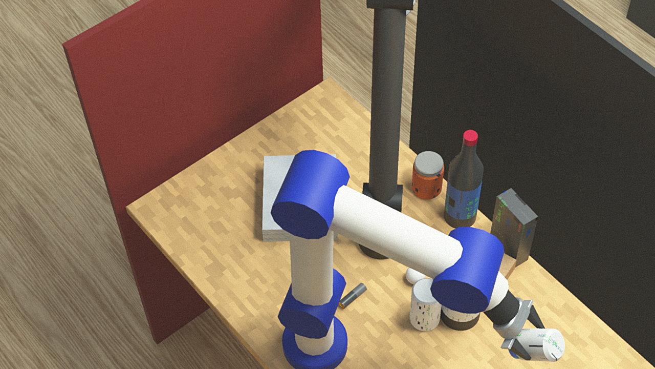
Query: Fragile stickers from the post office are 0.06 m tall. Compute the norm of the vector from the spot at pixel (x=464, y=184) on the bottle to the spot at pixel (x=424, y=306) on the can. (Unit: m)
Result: About 0.29 m, straight-line.
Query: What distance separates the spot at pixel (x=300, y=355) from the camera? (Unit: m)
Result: Estimated at 2.37 m.
